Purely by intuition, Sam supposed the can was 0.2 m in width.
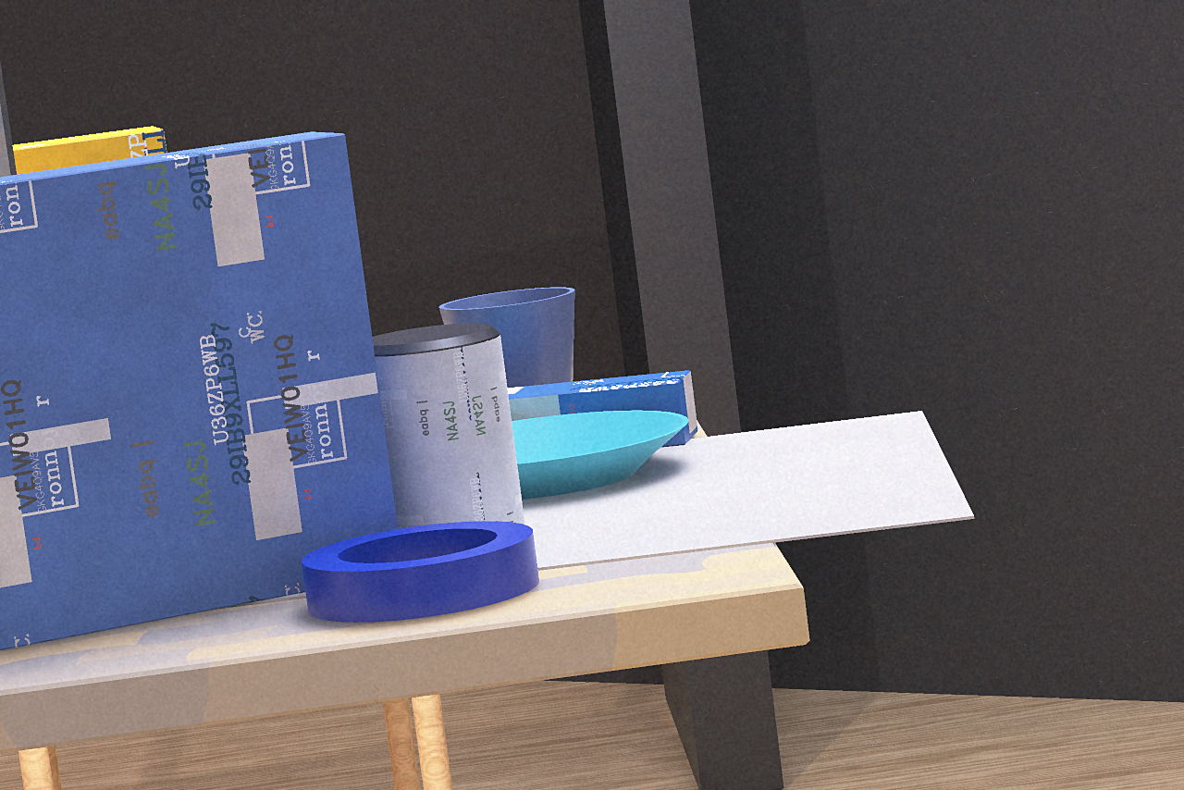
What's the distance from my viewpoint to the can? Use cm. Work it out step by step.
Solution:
Physical size ~ 6.4 cm
Endpoints: (386, 436), (510, 420)
Size in the image = sqrt((510 - 386)**2 + (436 - 420)**2) = 125 px
Focal length ~ 3560 px
Depth = focal length * physical size / size in the image = 3560 * 6.4 / 125 = 182.3 cm
